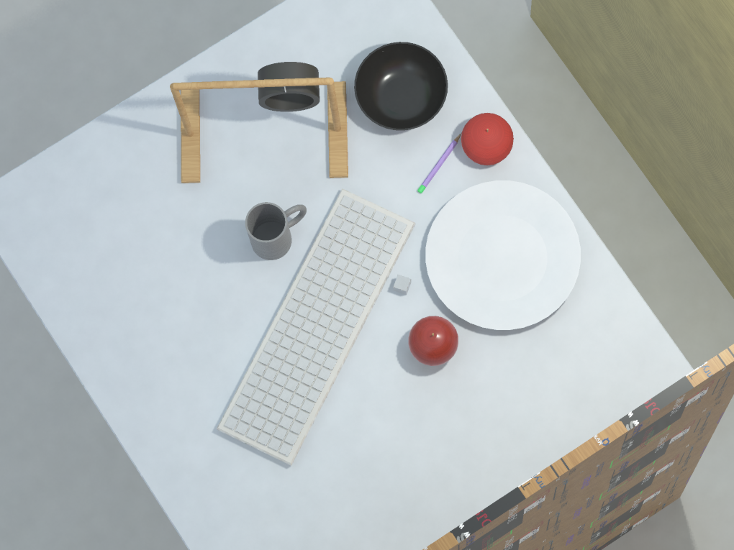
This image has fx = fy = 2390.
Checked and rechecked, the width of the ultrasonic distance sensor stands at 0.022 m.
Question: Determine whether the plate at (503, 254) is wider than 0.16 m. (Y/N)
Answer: Y.

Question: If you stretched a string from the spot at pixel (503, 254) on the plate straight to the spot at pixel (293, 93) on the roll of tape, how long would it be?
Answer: Straight line: 0.42 m.

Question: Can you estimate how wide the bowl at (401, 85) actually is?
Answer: That'd be about 0.15 m.

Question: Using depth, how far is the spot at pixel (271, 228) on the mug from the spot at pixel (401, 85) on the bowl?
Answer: Roughly 0.32 m in a straight line.

